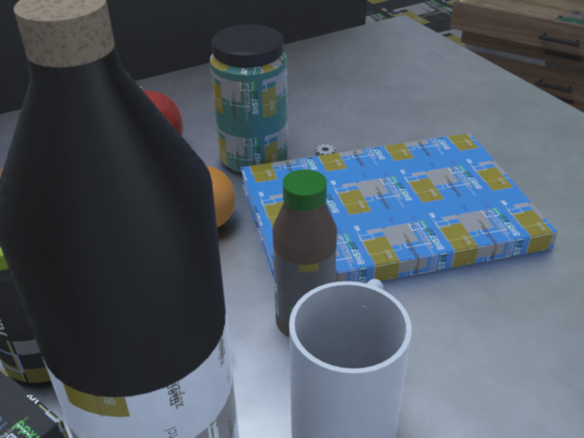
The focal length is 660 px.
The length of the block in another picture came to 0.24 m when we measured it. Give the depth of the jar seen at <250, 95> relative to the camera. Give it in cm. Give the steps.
True size ~ 13.6 cm
Opposite edges: (245, 24), (258, 164)
Size in pixels = sqrt((258 - 245)**2 + (164 - 24)**2) = 141 px
Depth = focal length * true size / size in pixels = 660 * 13.6 / 141 = 63.7 cm
